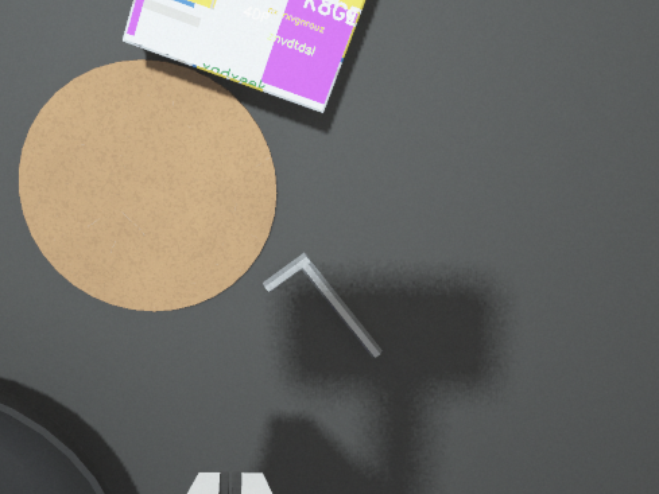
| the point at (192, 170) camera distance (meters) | 0.263 |
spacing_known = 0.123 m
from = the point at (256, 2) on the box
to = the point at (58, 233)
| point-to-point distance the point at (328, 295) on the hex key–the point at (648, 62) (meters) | 0.152 |
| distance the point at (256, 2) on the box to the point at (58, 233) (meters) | 0.123 |
